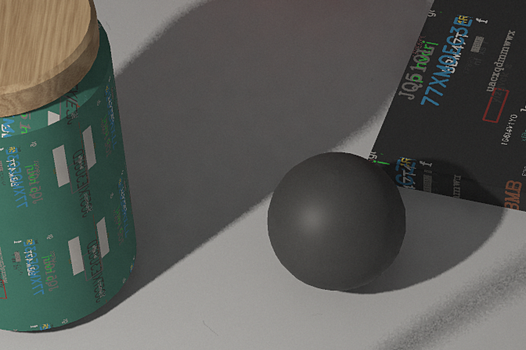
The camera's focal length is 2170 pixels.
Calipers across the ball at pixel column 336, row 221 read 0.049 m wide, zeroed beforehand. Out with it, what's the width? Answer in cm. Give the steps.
Physical size ≈ 4.9 cm, as given
There's nothing to calculate: the width is 4.9 cm.
